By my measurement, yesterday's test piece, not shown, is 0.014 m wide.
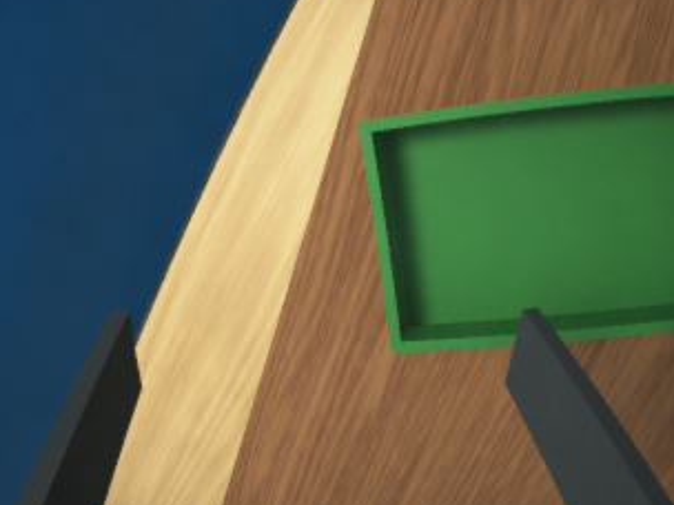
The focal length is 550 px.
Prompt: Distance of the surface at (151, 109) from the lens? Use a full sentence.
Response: Seen from the camera, the surface at (151, 109) lies at a depth of 0.776 m.

